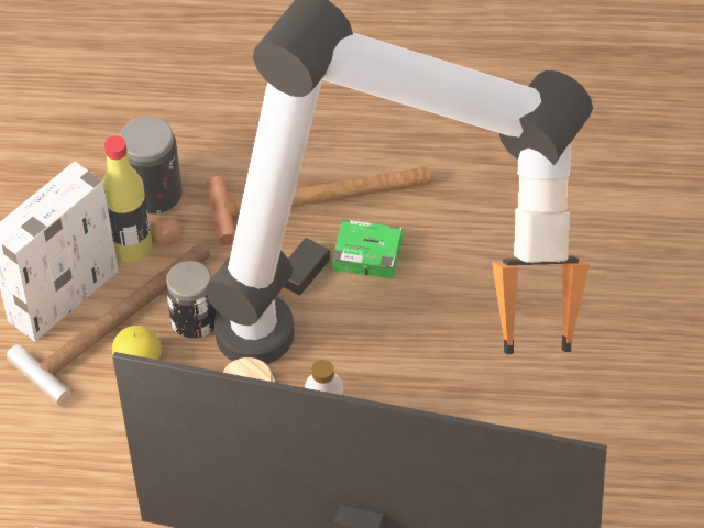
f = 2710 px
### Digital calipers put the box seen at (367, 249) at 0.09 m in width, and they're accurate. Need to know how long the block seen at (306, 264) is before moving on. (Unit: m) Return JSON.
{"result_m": 0.08}

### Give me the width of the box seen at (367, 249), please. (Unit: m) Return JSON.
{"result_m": 0.09}

